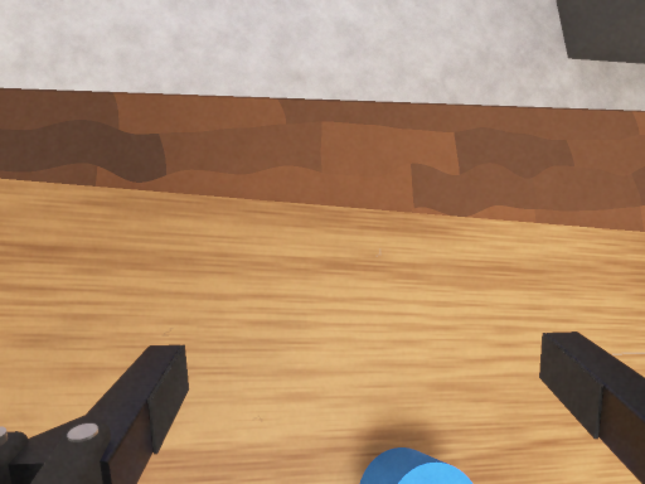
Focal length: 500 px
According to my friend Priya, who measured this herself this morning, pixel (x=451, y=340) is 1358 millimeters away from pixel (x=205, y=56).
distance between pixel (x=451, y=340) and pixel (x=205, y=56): 1358 millimeters
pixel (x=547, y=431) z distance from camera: 292 millimeters
